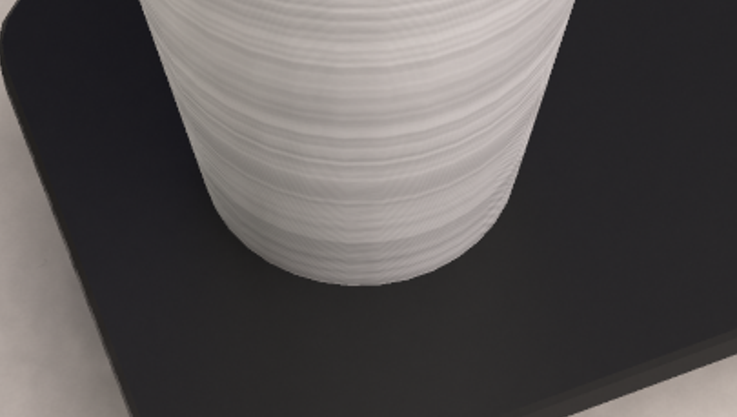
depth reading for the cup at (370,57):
27 centimetres
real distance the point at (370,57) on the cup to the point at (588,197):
8 centimetres
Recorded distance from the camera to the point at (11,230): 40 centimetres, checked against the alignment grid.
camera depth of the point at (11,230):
40 centimetres
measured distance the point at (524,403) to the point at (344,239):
4 centimetres
